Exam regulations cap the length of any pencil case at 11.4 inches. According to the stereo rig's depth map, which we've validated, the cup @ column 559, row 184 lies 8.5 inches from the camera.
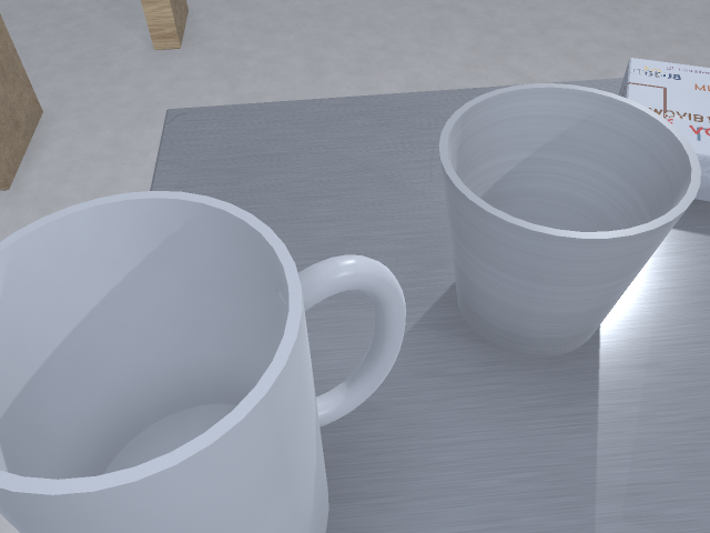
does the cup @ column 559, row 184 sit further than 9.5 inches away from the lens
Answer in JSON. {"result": false}
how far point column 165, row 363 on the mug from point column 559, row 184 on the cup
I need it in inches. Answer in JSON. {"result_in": 5.4}
